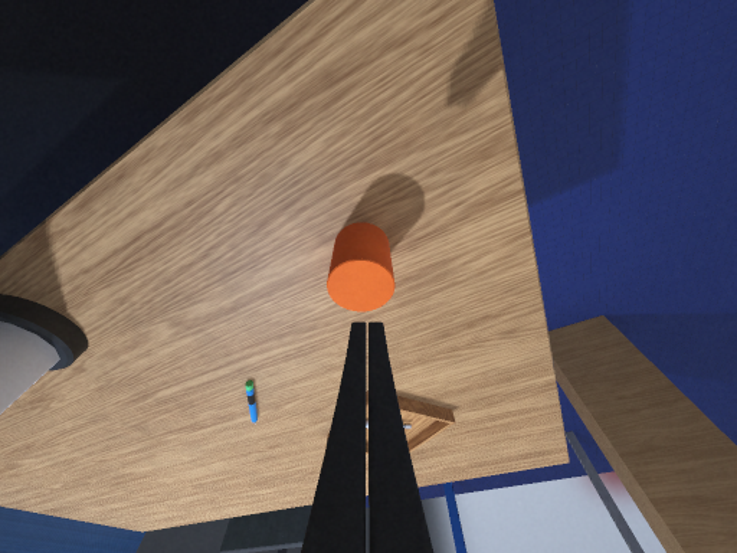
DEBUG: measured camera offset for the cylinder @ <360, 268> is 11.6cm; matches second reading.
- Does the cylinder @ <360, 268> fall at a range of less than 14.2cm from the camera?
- yes
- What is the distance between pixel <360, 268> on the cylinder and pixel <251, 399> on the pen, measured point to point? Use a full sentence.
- Taking depth into account, pixel <360, 268> on the cylinder and pixel <251, 399> on the pen are 20.9cm apart.
